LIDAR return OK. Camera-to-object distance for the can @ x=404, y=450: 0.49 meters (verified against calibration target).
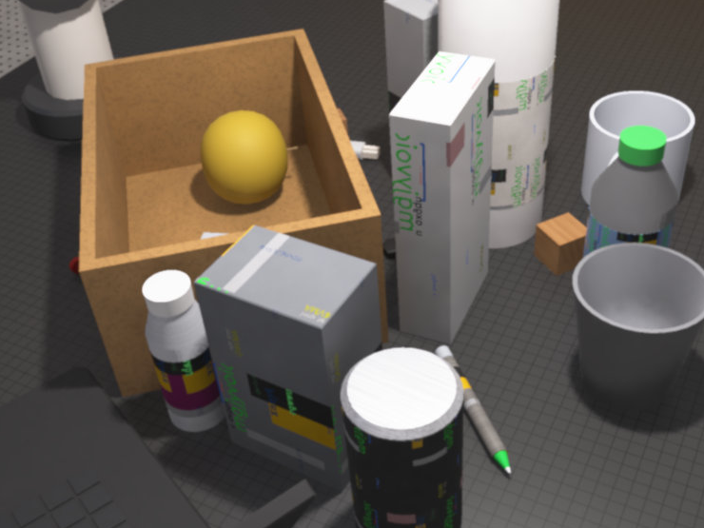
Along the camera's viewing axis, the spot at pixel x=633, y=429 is 0.63 meters out.
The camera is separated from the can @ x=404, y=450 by 0.49 meters.
